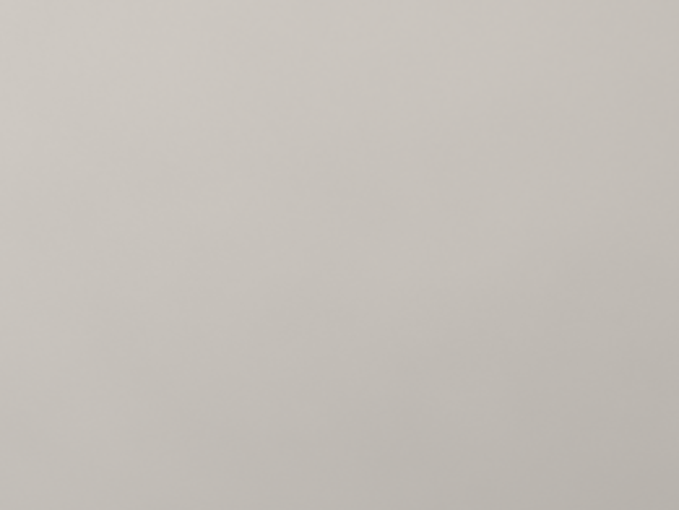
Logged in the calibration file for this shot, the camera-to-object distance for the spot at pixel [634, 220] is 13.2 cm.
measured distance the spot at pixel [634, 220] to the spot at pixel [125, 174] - 7.8 cm.
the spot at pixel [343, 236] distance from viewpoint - 13.7 cm.
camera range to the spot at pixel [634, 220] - 13.2 cm.
